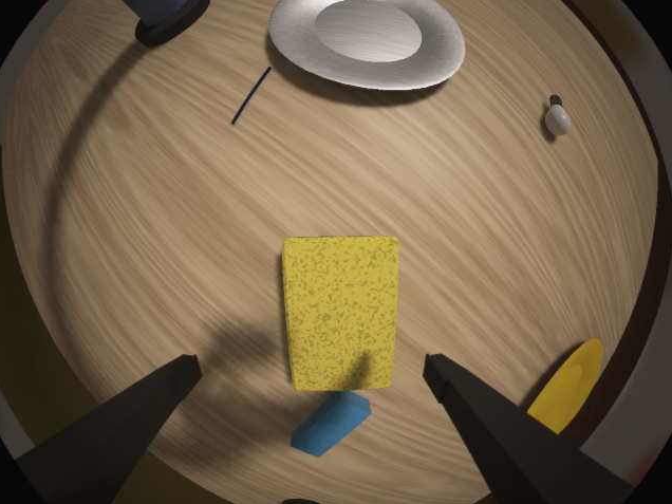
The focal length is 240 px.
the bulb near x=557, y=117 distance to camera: 5 inches
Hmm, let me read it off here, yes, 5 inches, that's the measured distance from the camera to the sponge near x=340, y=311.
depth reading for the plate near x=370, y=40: 5 inches
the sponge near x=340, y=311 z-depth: 5 inches
